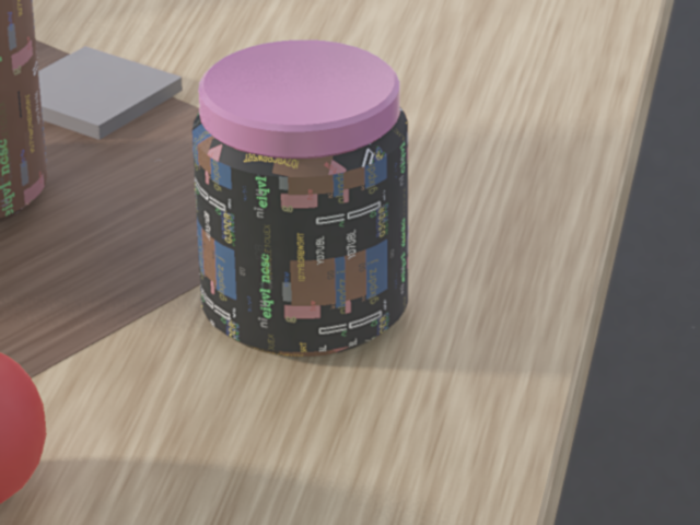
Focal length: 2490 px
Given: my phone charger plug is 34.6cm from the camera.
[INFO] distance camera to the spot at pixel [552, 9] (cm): 129.5
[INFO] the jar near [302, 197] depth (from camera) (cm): 96.6
